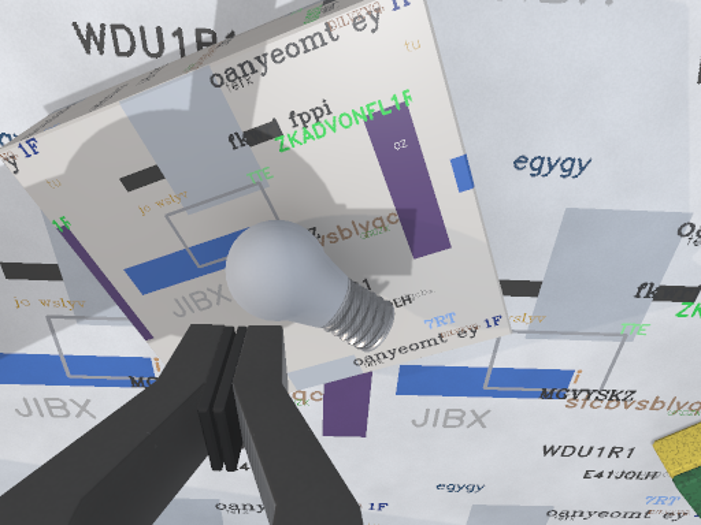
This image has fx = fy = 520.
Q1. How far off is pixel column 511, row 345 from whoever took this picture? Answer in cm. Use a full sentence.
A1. The z-distance from the camera to pixel column 511, row 345 is 22.5 centimetres.

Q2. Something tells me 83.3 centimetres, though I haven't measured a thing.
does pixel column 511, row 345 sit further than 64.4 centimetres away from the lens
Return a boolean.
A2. False

